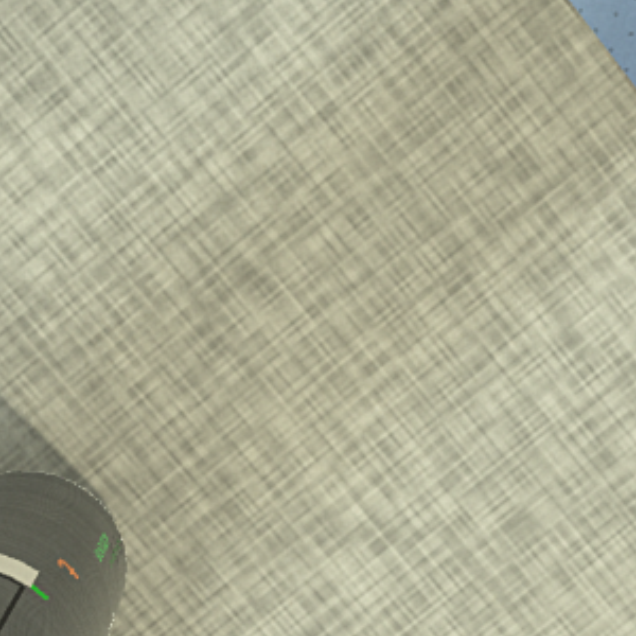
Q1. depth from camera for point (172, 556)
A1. 330 mm

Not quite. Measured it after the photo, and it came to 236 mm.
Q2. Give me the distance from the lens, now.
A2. 236 mm

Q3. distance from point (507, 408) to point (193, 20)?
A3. 117 mm

